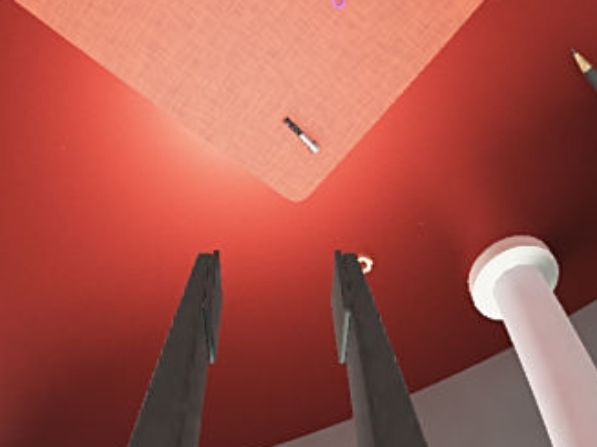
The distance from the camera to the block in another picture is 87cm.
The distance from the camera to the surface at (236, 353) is 57cm.
